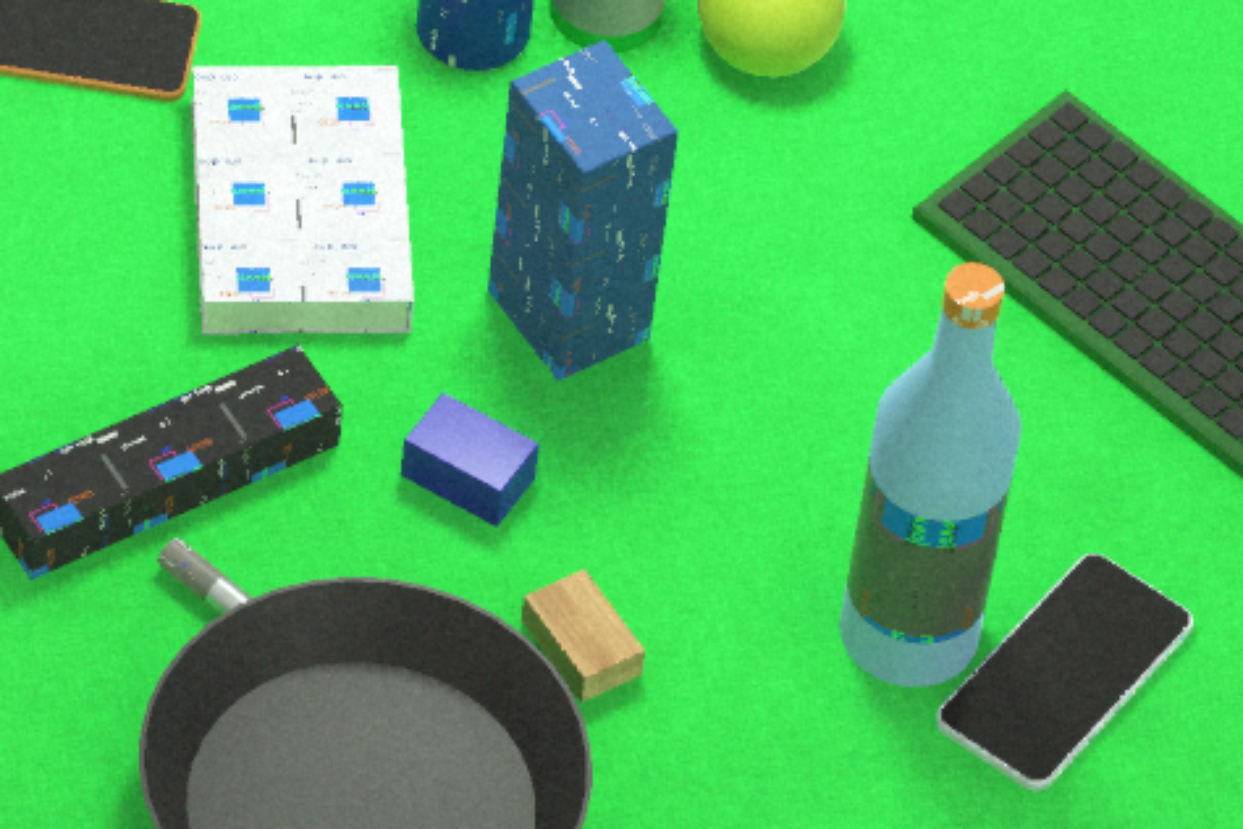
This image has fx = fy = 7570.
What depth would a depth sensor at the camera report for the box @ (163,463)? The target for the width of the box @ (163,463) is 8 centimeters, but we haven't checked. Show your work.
Actual size ≈ 5.9 cm
Endpoints: (144, 412), (187, 511)
Apparent size = √((187 - 144)² + (511 - 412)²) = 108 px
Distance from the camera = focal length × actual size / apparent size = 7570 × 5.9 / 108 = 413.5 cm
